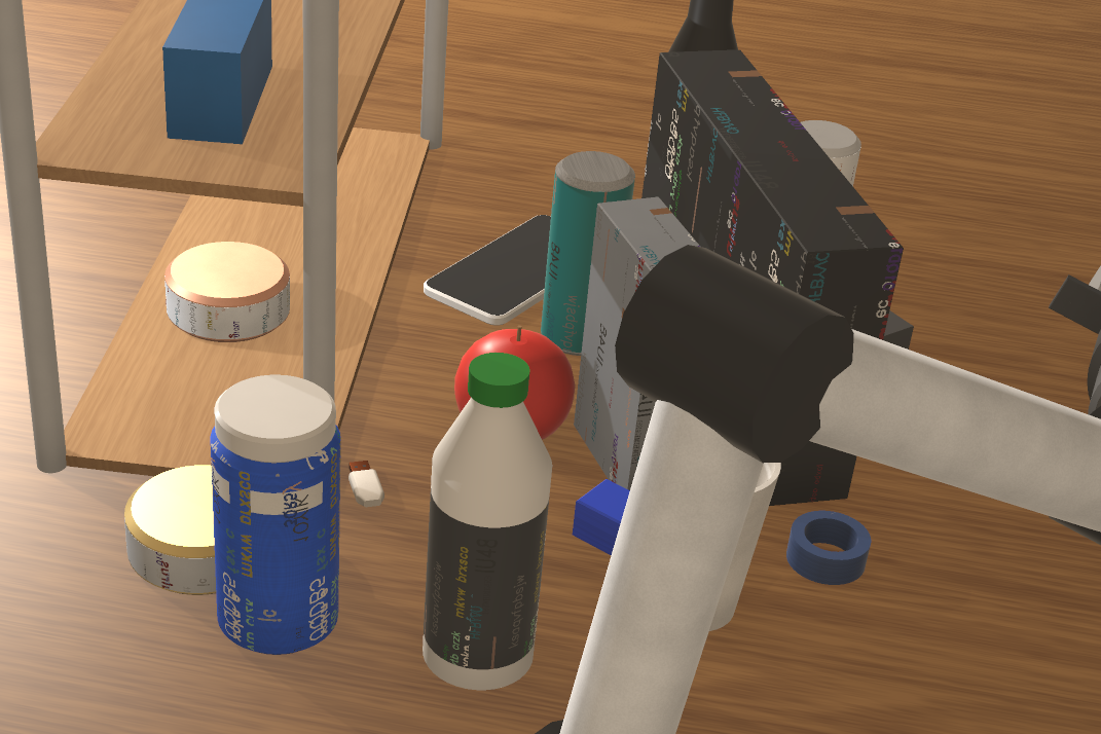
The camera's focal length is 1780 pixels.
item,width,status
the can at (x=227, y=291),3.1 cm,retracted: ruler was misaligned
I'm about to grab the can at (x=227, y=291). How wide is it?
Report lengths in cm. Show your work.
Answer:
Distance from the camera: about 120.3 cm
Edges: (166, 291), (289, 291)
Size in pixels = 289 - 166 = 123 px
Physical size = distance from the camera * size in pixels / focal length = 120.3 * 123 / 1780 = 8.3 cm
